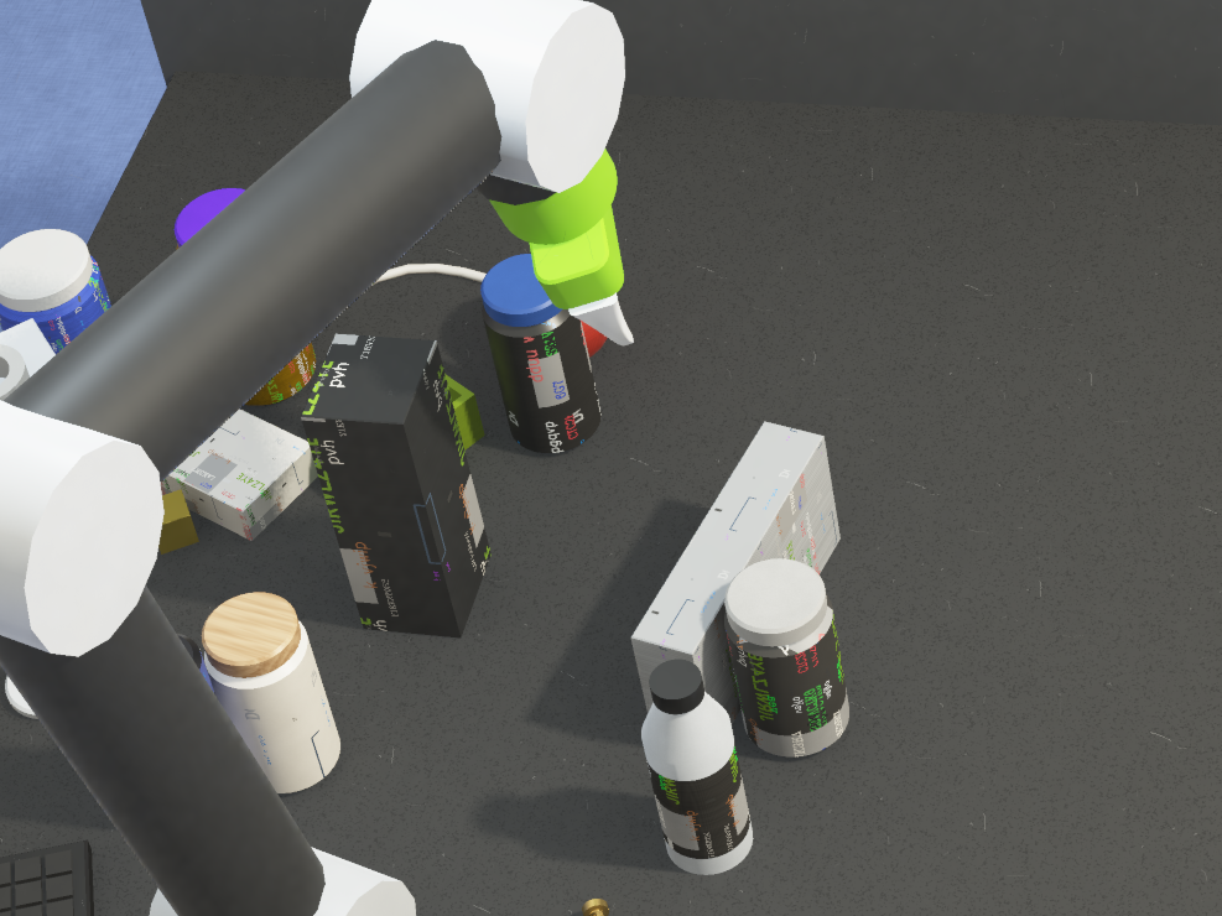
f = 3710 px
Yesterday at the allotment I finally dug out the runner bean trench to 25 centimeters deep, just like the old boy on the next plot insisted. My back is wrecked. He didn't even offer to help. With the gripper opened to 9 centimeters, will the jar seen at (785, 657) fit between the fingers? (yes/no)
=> Yes.
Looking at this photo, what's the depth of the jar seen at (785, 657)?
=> The camera is separated from the jar seen at (785, 657) by 215 centimeters.
